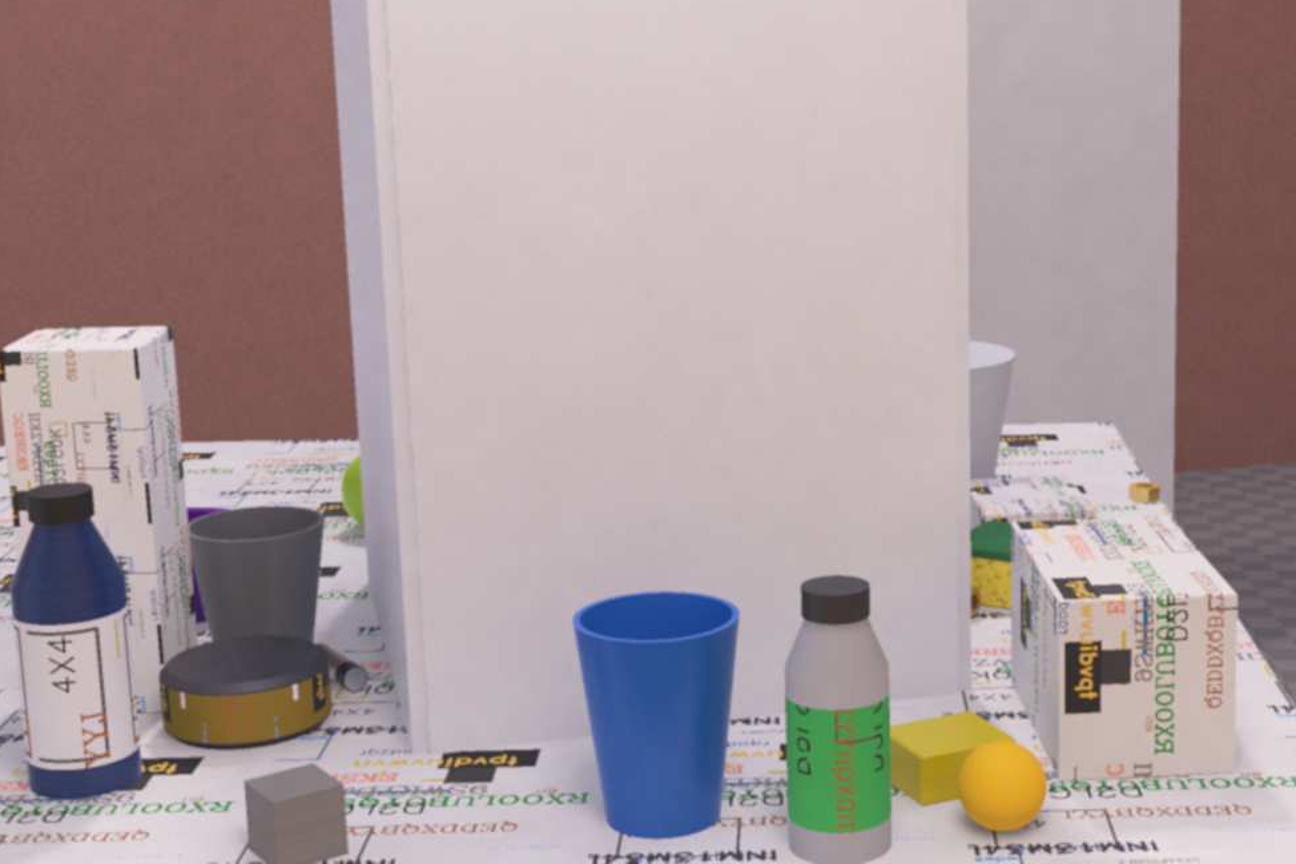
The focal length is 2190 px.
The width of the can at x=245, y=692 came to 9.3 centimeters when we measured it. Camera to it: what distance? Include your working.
Actual size ~ 9.3 cm (given)
Edge pixels: (162, 699), (330, 685)
Size in the image = sqrt((330 - 162)**2 + (699 - 685)**2) = 169 px
Depth = focal length * actual size / size in the image = 2190 * 9.3 / 169 = 120.5 cm
